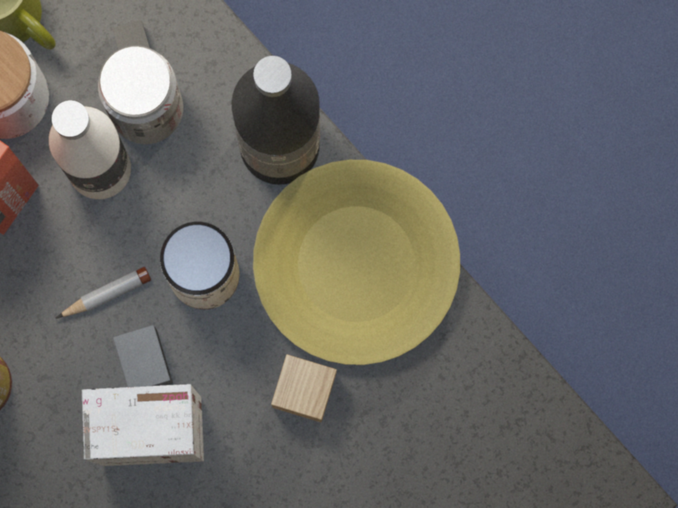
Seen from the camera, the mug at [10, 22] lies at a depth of 1.9 metres.
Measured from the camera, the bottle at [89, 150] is 1.8 metres away.
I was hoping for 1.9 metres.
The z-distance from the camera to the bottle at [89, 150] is 1.8 metres.
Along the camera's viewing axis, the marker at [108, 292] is 1.9 metres out.
